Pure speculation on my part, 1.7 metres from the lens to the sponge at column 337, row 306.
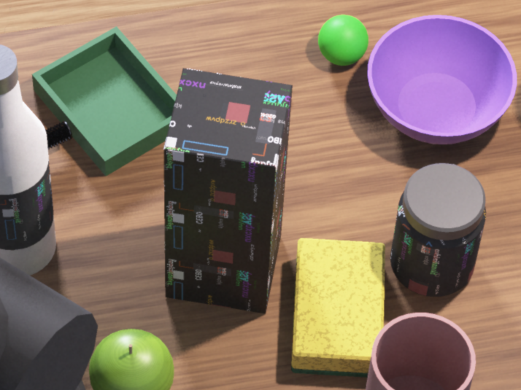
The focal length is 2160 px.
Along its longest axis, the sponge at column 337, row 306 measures 0.1 metres.
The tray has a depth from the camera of 1.7 metres.
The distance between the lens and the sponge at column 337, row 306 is 1.57 metres.
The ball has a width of 0.04 metres.
